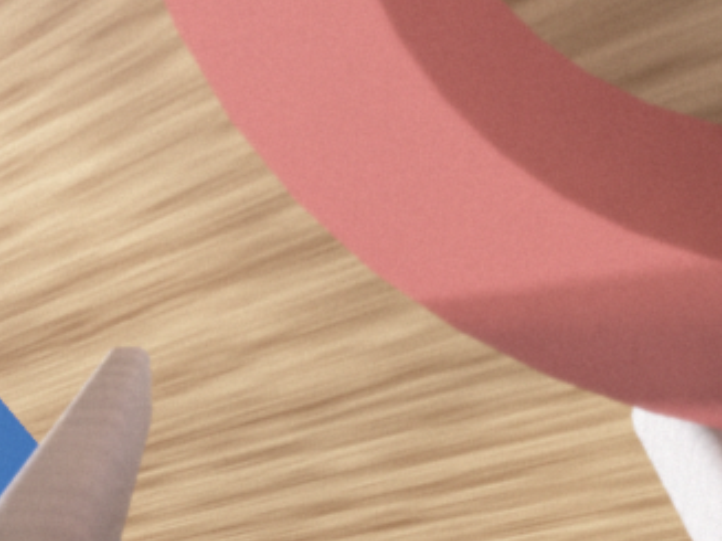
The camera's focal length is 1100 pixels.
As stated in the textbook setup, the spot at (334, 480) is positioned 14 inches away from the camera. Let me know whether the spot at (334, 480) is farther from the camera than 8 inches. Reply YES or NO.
YES
